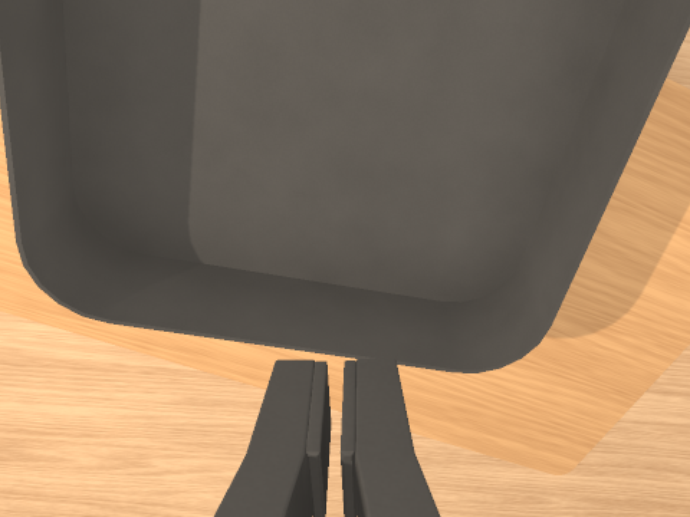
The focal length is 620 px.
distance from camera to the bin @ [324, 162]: 0.282 m
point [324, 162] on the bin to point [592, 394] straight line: 0.215 m
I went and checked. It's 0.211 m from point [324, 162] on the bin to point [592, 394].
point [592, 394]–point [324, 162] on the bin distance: 0.211 m
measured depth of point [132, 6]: 0.244 m
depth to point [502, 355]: 0.276 m
